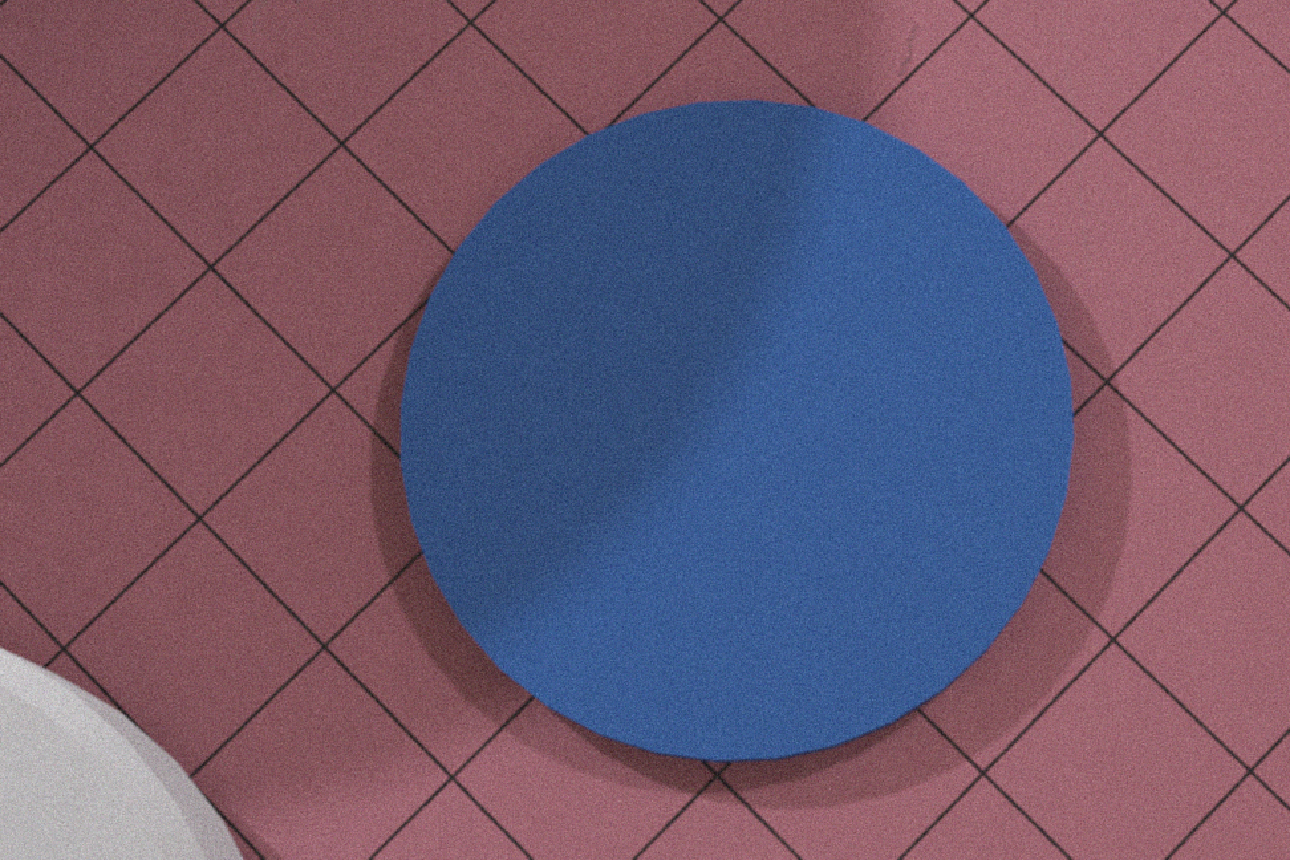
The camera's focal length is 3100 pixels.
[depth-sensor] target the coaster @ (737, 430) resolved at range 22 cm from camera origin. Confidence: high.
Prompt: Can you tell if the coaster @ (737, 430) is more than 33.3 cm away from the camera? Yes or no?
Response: No.

